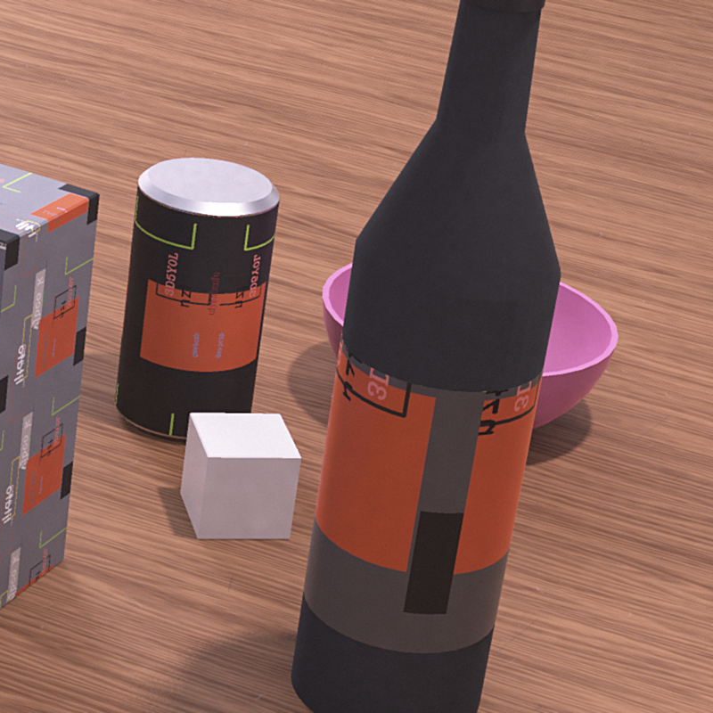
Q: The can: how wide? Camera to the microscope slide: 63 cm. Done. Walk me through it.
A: Depth ≈ 108.8 cm
Edges: (126, 292), (264, 308)
Size in pixels = √((264 − 126)² + (308 − 292)²) = 139 px
Focal length ≈ 2330 px
Physical size = depth × size in pixels ÷ focal length = 108.8 × 139 ÷ 2330 = 6.5 cm
